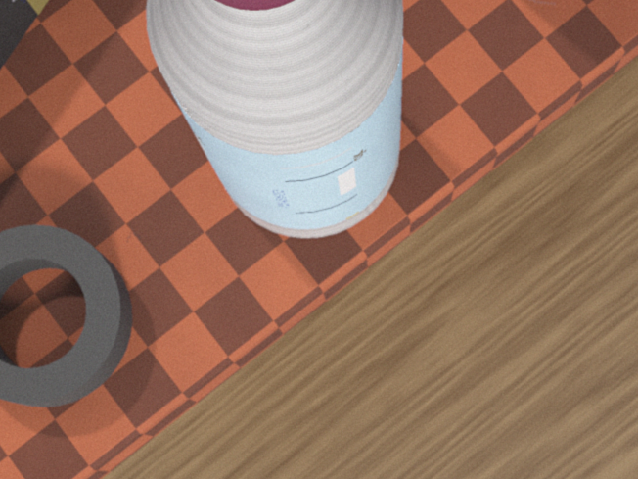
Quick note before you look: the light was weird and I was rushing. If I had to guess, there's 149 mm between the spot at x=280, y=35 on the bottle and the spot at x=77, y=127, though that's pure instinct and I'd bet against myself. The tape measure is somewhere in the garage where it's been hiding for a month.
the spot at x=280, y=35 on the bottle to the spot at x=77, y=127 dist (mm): 173
